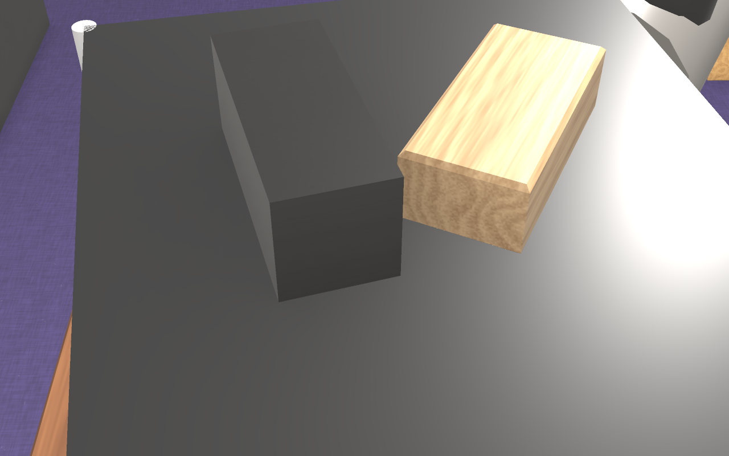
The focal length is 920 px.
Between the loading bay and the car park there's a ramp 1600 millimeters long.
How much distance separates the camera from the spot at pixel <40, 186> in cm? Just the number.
178.3
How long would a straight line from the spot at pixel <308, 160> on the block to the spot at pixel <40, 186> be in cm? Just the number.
168.6
